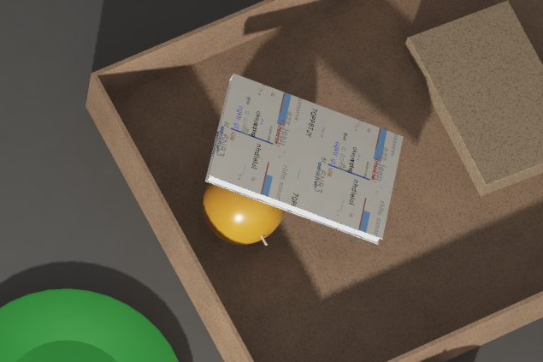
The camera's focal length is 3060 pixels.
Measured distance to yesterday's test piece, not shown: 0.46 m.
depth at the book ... 3.01 m
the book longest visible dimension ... 0.19 m
